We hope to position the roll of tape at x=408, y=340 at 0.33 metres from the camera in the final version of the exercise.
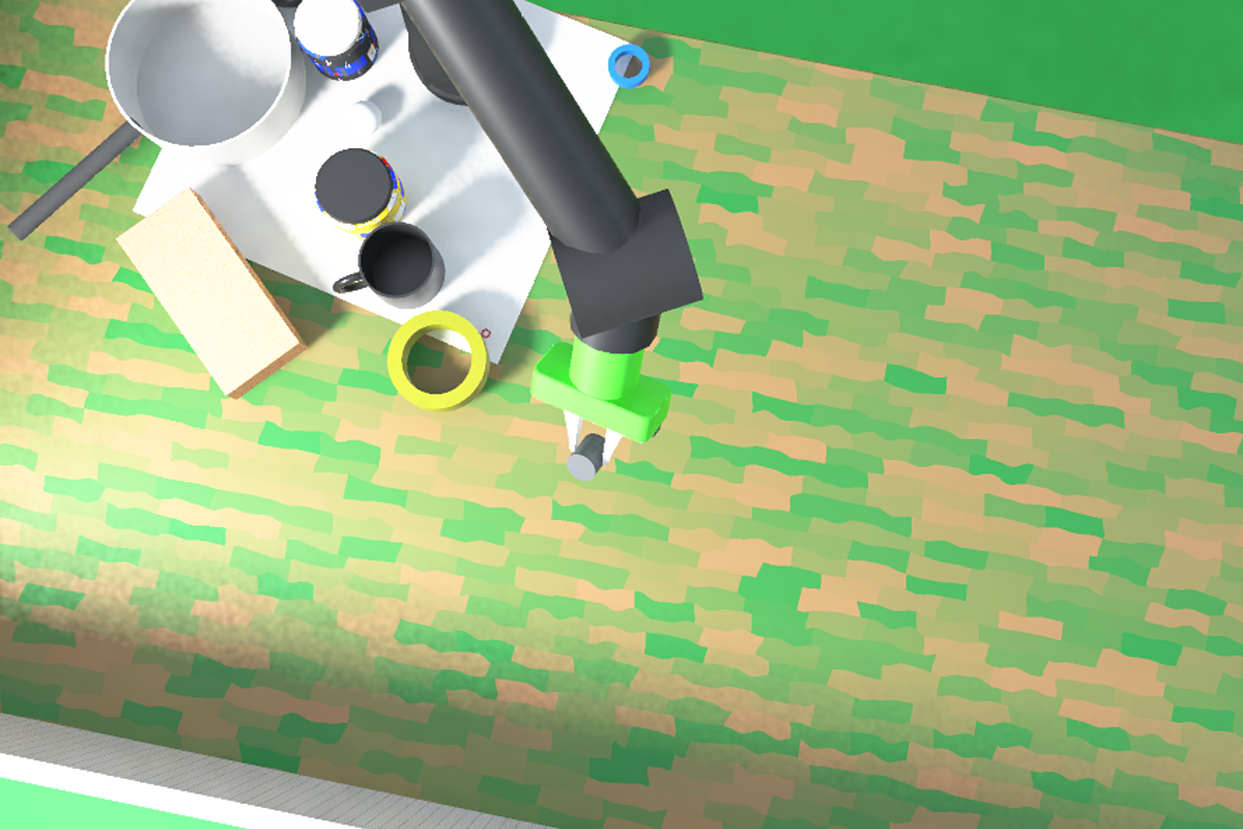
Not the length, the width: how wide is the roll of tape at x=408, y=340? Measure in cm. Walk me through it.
Distance ≈ 235.4 cm
Edges: (403, 326), (474, 397)
Apparent span = √((474 - 403)² + (397 - 326)²) = 100 px
Focal length ≈ 2180 px
True span = distance × apparent span / focal length = 235.4 × 100 / 2180 = 10.8 cm
